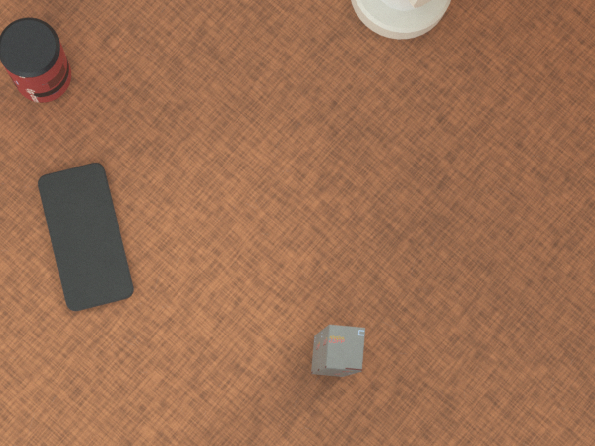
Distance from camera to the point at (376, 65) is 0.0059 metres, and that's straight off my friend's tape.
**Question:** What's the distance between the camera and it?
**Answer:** Roughly 1.54 metres. The 0.0059 metres figure must have the wrong number or unit.

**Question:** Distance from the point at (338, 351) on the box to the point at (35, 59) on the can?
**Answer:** 0.45 metres

